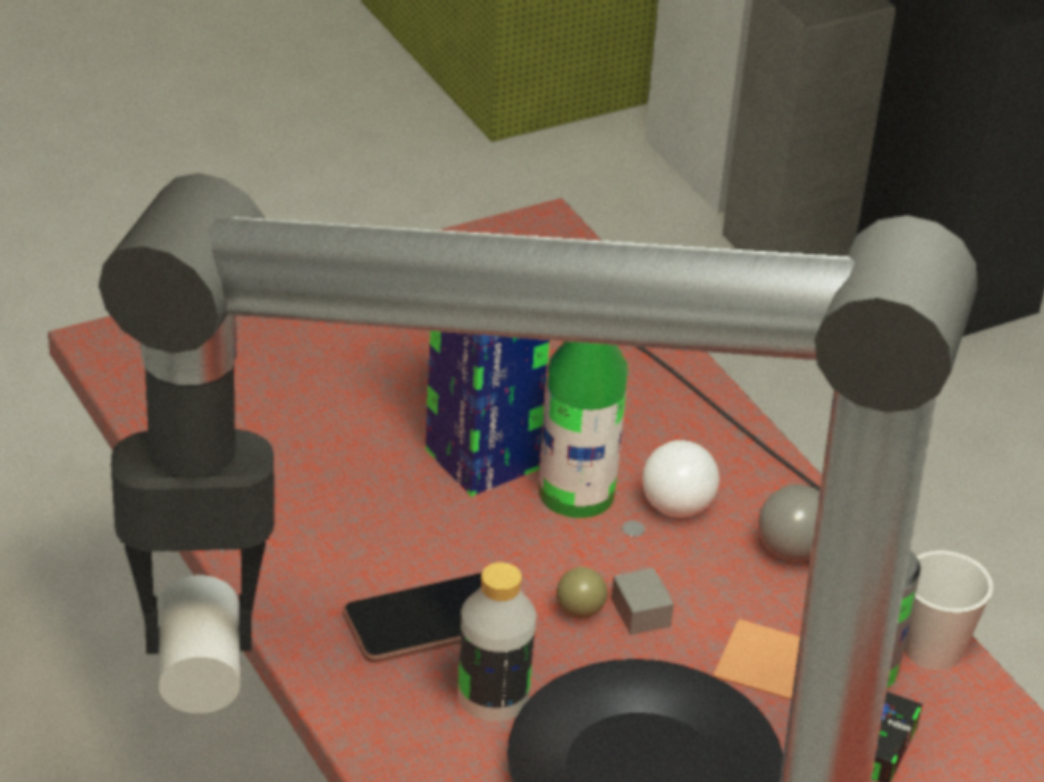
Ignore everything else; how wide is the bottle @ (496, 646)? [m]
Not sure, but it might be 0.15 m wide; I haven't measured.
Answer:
The width across the bottle @ (496, 646) works out to 0.06 m.
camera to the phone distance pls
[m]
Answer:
Seen from the camera, the phone lies at a depth of 2.09 m.
